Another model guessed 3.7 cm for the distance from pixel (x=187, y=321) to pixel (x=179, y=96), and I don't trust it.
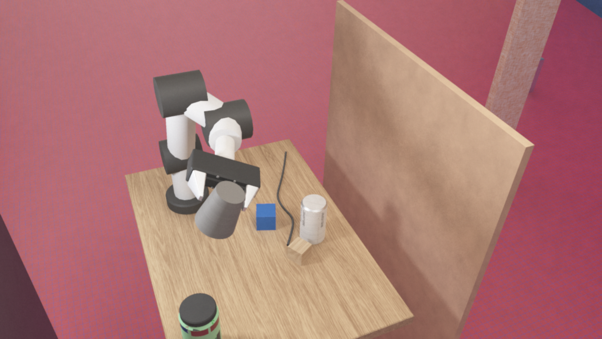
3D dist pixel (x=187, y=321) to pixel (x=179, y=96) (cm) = 45.3
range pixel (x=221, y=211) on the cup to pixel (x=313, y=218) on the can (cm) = 39.1
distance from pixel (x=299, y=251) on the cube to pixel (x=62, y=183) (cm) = 182.2
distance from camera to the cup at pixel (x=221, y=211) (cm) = 90.2
